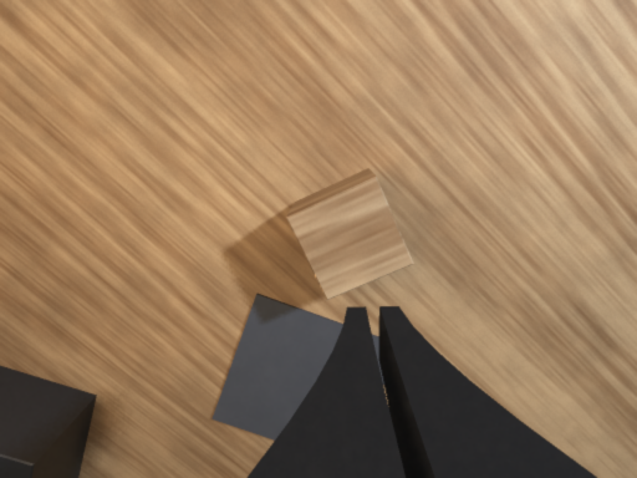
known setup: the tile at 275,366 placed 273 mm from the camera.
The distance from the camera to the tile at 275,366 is 273 mm.
